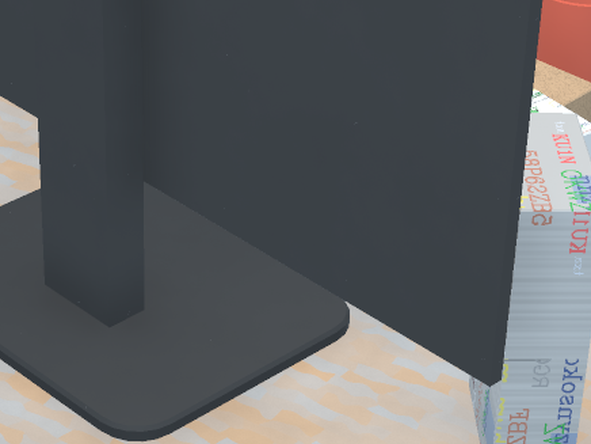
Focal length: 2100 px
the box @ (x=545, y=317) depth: 975 mm.
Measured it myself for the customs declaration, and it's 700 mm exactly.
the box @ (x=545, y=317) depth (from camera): 700 mm.
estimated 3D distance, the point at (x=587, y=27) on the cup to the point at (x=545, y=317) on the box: 272 mm.
